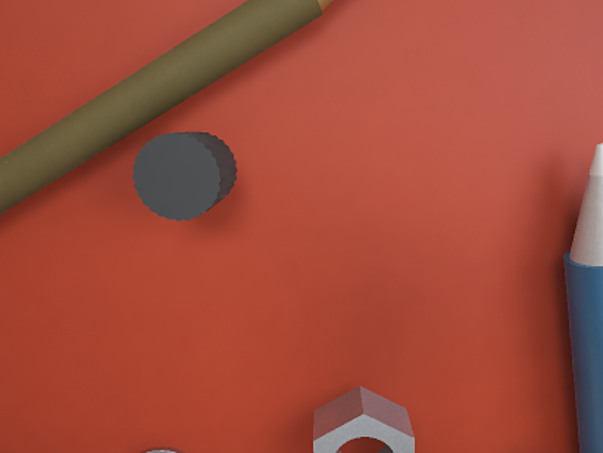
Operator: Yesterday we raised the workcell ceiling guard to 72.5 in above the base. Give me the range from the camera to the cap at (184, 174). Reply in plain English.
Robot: About 3.9 in from the camera.
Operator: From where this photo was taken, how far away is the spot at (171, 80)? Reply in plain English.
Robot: Maybe 4.2 in.
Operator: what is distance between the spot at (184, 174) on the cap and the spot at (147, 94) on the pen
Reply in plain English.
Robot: ~0.8 in
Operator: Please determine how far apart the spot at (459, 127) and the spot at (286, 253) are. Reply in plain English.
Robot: ~2.1 in
